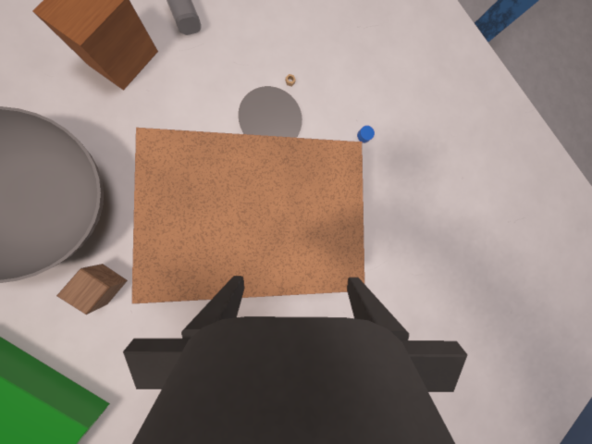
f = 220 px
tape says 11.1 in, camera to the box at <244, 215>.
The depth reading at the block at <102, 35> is 11.4 in.
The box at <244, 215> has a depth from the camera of 11.1 in.
